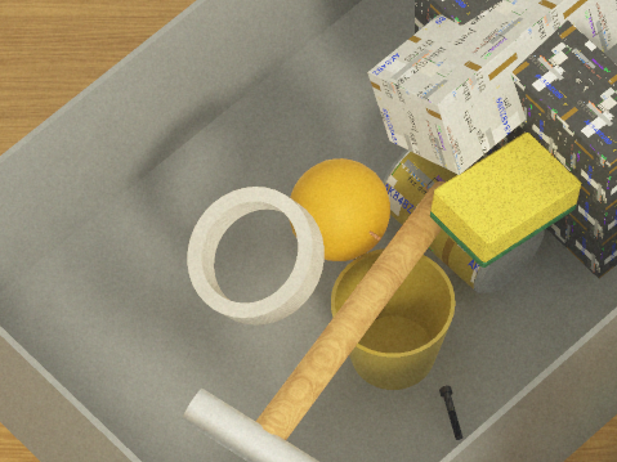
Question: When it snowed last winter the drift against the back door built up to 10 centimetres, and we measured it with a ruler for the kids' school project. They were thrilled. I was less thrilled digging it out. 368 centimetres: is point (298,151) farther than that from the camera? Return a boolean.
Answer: false

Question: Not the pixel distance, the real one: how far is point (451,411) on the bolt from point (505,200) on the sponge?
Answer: 17 centimetres

